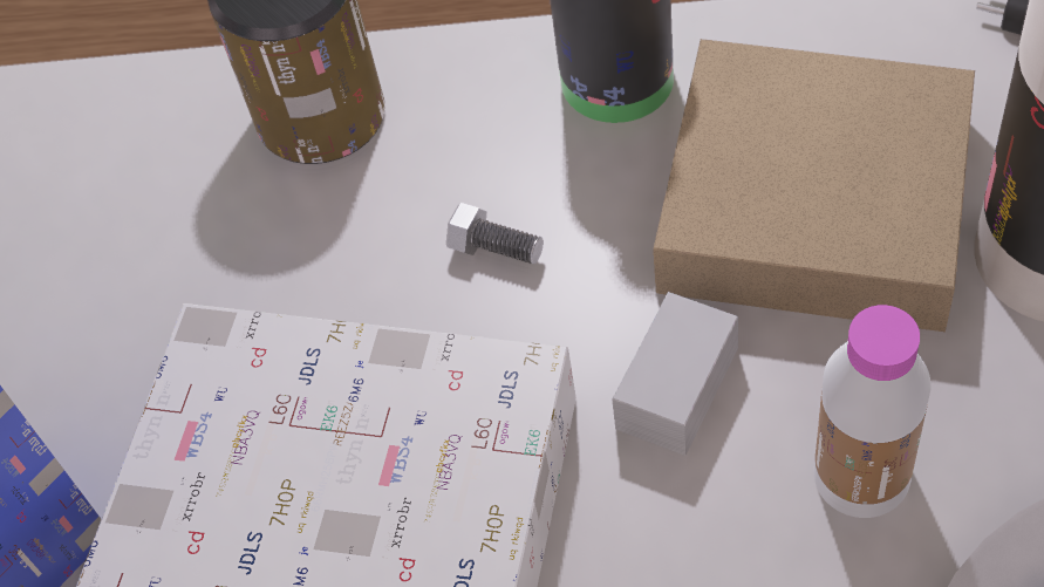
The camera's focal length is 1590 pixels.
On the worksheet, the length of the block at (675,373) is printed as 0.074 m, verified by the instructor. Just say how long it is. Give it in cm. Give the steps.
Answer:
Actual size: about 7.4 cm, as given
Answer: 7.4 cm
